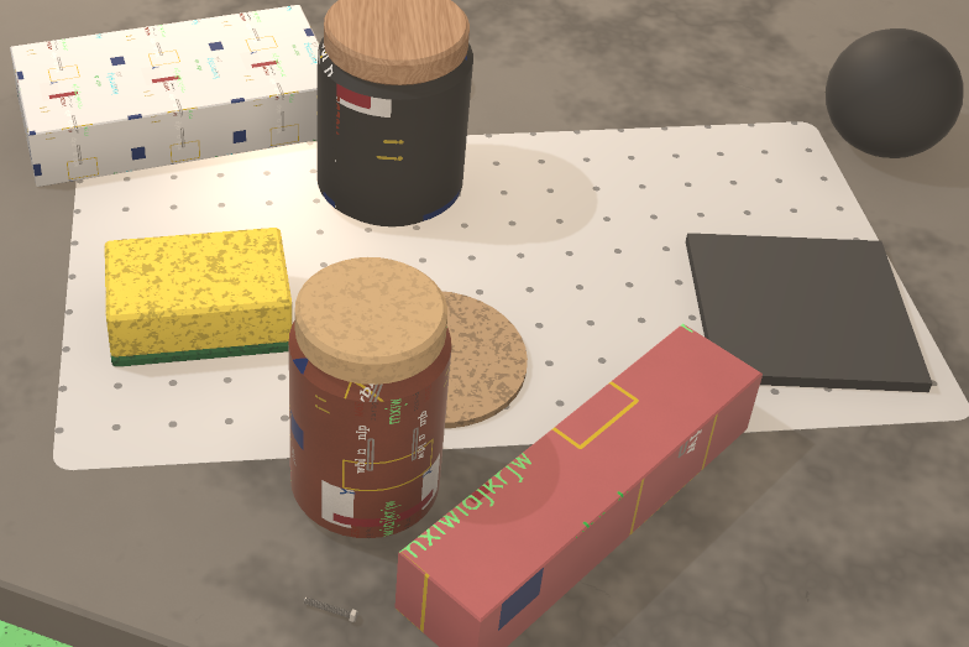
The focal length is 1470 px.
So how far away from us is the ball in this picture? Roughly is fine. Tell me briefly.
Its depth is about 0.79 m.
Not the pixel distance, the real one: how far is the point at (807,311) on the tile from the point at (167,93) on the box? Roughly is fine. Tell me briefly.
About 0.36 m, straight-line.
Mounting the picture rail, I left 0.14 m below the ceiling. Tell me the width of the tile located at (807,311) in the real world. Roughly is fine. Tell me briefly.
It measures about 0.1 m.
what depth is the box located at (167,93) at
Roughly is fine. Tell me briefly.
About 0.81 m.
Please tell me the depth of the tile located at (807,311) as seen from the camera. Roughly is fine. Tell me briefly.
I'd say 0.73 m.
